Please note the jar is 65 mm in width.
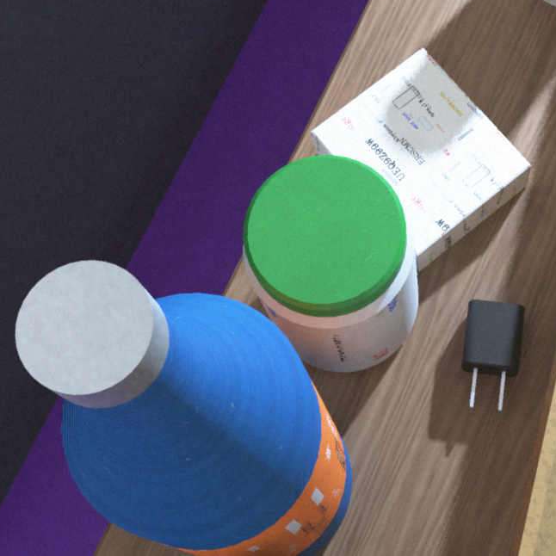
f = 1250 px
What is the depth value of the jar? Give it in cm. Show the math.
True size ≈ 6.5 cm (as stated)
Endpoints: (261, 302), (411, 221)
Size in the image = √((411 − 261)² + (302 − 221)²) = 170 px
Distance from the camera = focal length × true size ÷ size in the image = 1250 × 6.5 ÷ 170 = 47.8 cm
